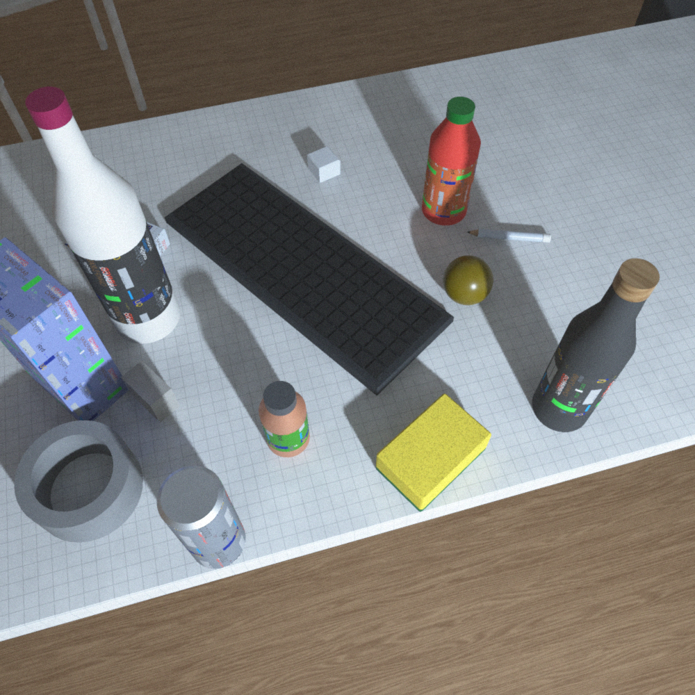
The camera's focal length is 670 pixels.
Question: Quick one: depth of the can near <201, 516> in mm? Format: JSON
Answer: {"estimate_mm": 520}

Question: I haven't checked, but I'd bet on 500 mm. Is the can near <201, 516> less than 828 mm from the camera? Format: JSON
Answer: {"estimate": true}

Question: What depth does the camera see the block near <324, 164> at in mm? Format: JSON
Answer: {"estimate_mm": 866}

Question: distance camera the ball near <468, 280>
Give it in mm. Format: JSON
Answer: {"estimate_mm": 738}

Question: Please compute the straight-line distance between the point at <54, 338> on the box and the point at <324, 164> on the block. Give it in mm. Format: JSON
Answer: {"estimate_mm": 423}

